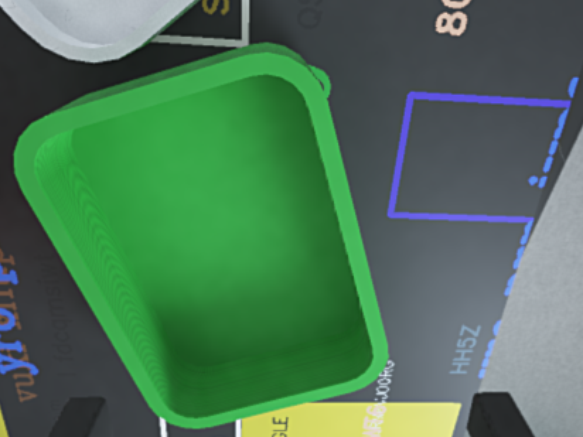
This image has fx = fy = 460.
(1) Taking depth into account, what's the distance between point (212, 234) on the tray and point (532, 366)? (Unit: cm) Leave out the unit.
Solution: 119
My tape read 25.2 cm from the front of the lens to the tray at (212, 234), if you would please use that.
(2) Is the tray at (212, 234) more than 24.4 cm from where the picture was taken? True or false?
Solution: true
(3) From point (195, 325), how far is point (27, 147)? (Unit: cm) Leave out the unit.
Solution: 14
